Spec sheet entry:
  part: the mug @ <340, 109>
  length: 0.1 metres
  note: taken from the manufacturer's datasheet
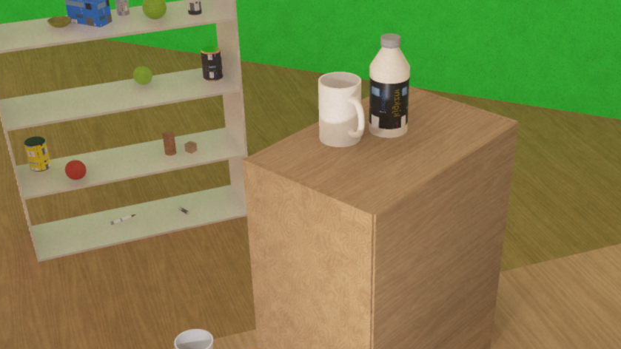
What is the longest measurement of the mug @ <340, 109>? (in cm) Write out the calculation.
True size = 10.0 cm (from the question)
There's nothing to calculate: the length is 10.0 cm.
